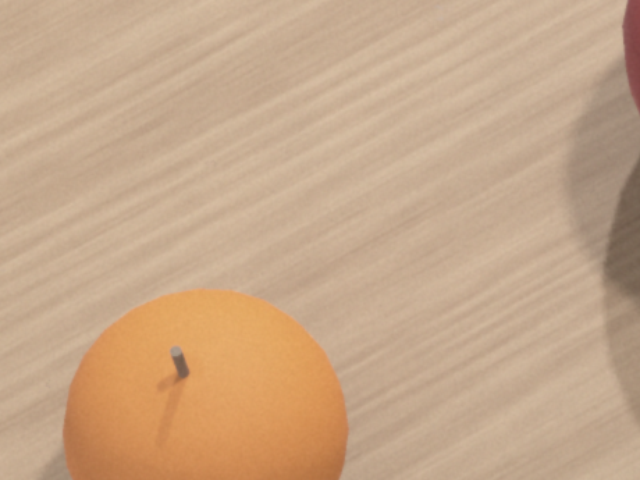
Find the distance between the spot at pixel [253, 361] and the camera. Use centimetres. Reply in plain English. Around 113.7 cm.
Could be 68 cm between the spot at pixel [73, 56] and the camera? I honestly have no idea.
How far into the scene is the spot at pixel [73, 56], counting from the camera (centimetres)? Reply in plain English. Roughly 123.9 cm from the viewpoint.
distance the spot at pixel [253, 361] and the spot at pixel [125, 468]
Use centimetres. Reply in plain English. Roughly 3.4 cm in a straight line.
